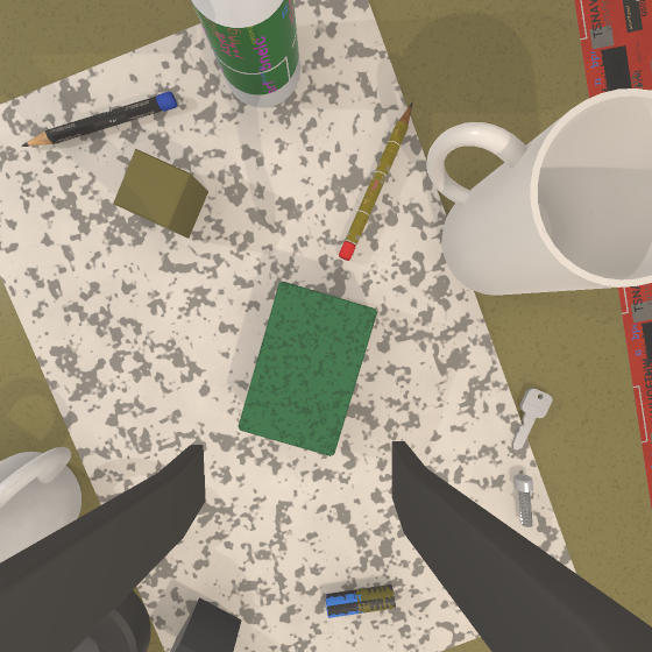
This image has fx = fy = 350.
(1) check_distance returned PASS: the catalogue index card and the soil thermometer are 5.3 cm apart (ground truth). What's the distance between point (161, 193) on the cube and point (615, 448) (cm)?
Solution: 36.4 cm
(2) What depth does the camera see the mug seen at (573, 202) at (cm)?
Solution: 22.2 cm
